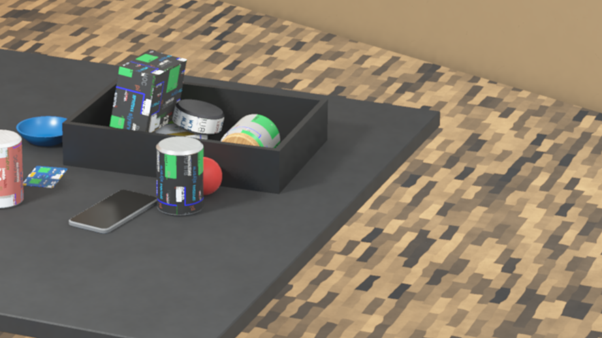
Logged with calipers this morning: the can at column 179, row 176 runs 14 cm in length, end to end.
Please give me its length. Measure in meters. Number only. 0.14
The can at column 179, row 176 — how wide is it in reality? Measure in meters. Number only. 0.08
